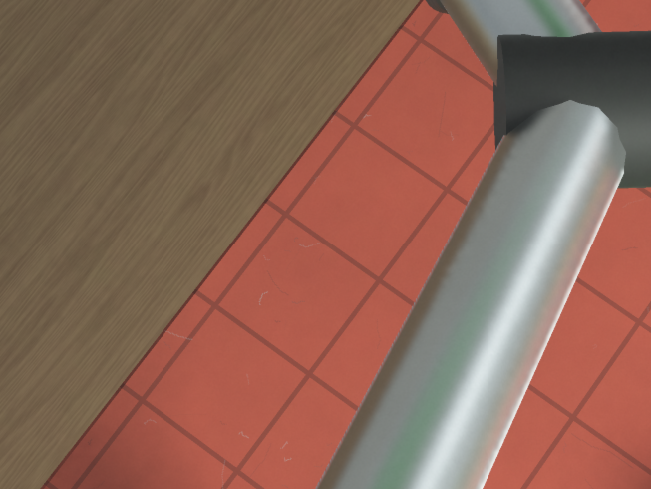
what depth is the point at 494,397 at The depth is 0.463 m.
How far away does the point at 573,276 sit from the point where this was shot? That's 0.51 m.
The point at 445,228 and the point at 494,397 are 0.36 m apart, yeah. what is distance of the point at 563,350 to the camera The camera is 0.777 m from the point at 563,350.
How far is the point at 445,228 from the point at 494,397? 0.36 m, going by the figure you gave.
